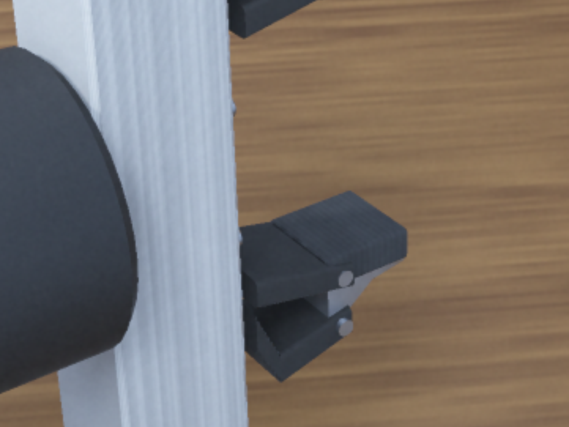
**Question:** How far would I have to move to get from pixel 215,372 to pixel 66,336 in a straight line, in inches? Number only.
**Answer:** 2.3

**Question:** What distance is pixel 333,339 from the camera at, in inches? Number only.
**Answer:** 15.6

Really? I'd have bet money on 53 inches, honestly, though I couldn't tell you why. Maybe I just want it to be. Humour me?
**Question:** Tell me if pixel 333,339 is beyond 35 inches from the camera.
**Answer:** No.

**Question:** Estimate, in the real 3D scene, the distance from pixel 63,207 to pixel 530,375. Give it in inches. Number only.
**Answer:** 10.6

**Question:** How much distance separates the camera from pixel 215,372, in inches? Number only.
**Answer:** 14.6

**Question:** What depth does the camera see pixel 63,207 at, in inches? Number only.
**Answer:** 12.1

